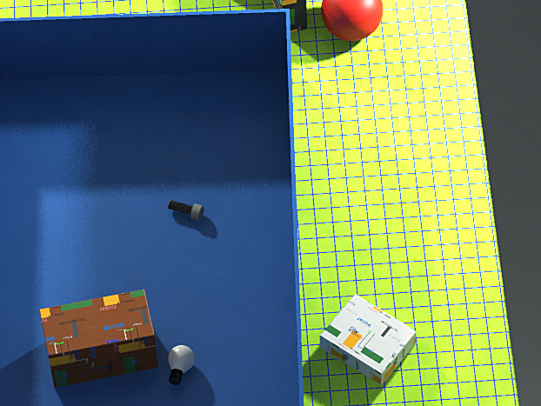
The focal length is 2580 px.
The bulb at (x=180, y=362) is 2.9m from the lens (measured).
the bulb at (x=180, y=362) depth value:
2.9m.
